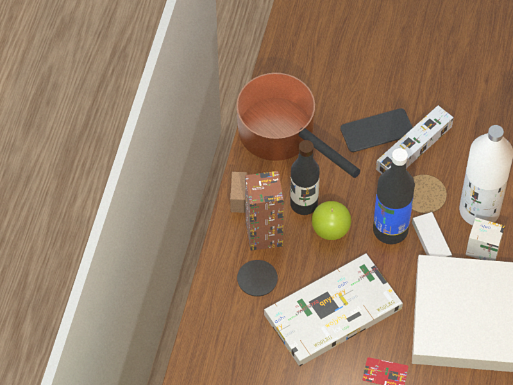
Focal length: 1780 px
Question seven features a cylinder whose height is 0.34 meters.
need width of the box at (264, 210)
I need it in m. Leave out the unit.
0.08
